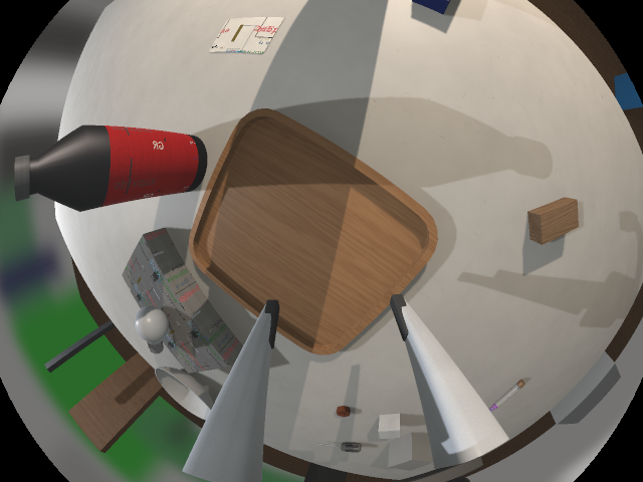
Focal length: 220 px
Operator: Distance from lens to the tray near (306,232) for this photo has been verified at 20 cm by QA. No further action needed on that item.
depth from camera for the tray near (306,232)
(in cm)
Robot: 20 centimetres
